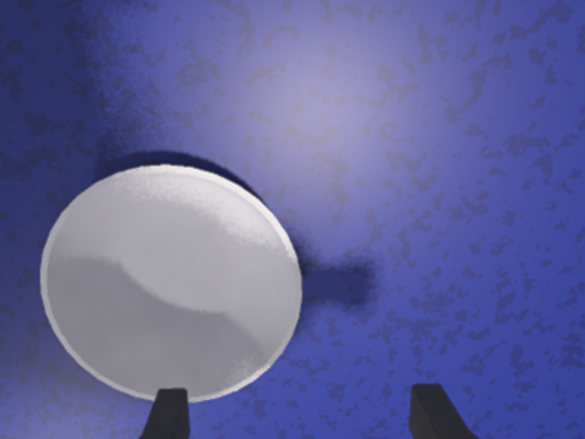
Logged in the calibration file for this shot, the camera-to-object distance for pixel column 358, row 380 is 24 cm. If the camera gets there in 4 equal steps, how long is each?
That would be 6 cm.
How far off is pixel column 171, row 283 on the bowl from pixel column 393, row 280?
I get 10 cm.
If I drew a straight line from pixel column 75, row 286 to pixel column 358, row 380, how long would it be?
I get 14 cm.
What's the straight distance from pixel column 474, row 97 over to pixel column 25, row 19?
18 cm
